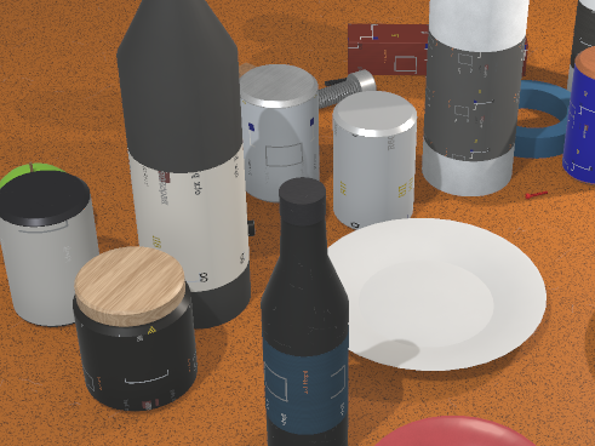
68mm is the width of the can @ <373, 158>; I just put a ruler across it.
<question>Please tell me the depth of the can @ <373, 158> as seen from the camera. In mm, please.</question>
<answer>1067</answer>
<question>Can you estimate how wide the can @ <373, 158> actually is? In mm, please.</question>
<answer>68</answer>
